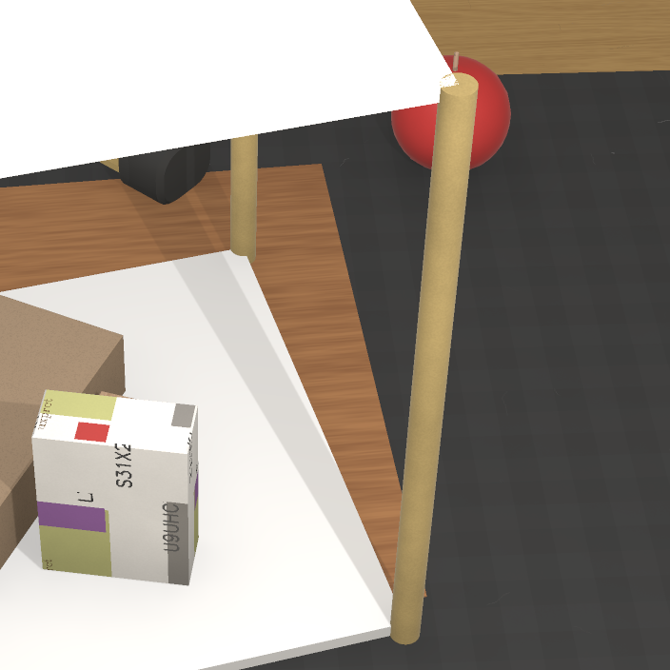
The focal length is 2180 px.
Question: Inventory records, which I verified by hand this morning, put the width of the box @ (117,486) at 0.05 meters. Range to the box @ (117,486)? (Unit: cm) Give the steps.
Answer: Real size = 5.0 cm, as given
Opposite edges: (35, 479), (197, 496)
Apparent size = √((197 − 35)² + (496 − 479)²) = 163 px
Depth = focal length × real size ÷ apparent size = 2180 × 5.0 ÷ 163 = 66.9 cm
